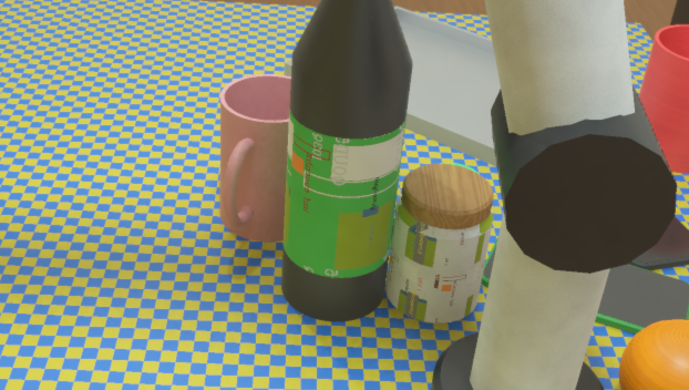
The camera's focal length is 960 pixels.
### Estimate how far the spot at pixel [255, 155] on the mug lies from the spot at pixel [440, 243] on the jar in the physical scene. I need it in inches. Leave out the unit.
6.2

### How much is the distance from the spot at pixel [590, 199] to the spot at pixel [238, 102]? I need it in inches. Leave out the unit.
14

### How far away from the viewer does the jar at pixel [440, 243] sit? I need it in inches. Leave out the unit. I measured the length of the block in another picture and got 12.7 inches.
25

